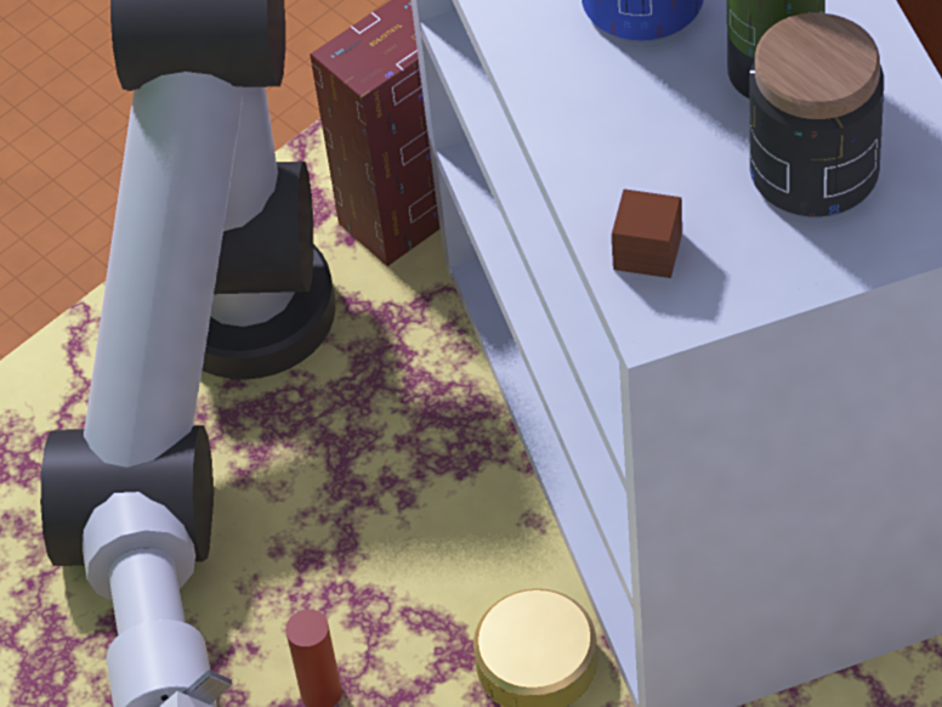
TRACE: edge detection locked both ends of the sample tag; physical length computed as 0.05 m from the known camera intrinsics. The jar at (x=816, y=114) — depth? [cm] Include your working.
True size ≈ 12.2 cm
Edge pixels: (816, 12), (816, 215)
Size in the image = 215 - 12 = 203 px
Focal length ≈ 3070 px
Depth = focal length · true size / size in the image = 3070 · 12.2 / 203 = 184.5 cm
